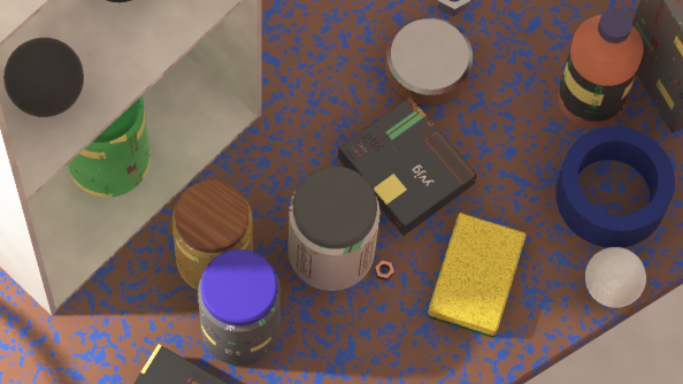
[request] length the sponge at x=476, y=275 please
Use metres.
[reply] About 0.11 meters.
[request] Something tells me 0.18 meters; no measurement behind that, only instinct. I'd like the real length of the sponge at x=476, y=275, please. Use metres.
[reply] 0.11 meters or so.
